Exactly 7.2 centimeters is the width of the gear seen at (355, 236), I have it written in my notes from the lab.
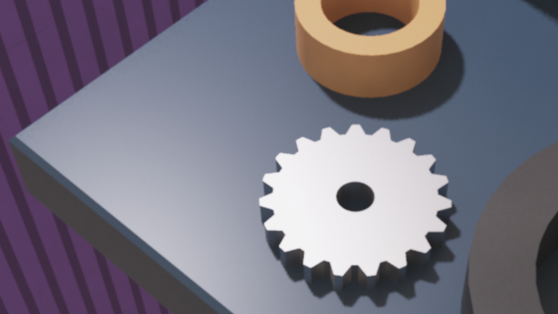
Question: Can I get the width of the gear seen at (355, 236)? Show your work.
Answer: Actual span = 7.2 cm (your figure)
There's nothing to calculate: the width is 7.2 cm.
